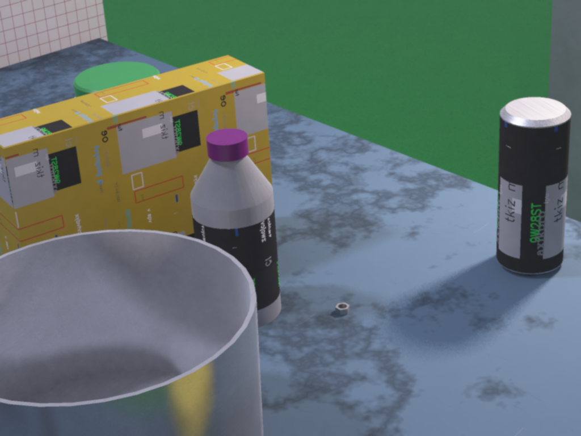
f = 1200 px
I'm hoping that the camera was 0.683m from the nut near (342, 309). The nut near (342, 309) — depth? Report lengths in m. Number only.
0.916

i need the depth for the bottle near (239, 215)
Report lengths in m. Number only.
0.863

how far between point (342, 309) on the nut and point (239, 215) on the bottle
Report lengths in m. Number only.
0.117

